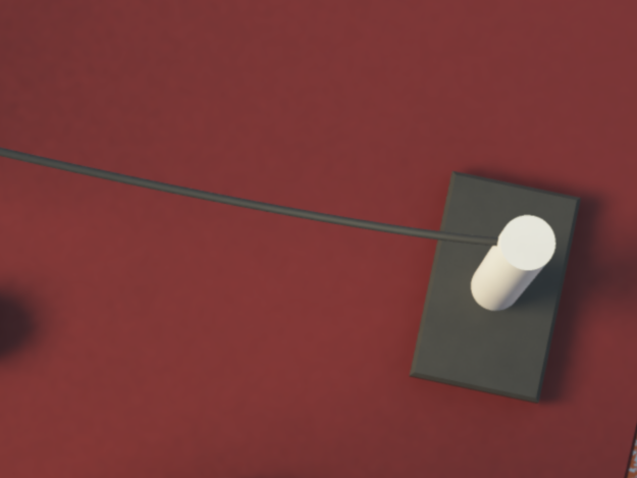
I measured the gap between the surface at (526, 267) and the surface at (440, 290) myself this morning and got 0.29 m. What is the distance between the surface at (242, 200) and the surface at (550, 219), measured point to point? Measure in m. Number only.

0.26

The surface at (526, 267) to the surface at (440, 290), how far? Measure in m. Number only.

0.29

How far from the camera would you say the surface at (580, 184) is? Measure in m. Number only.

2.75

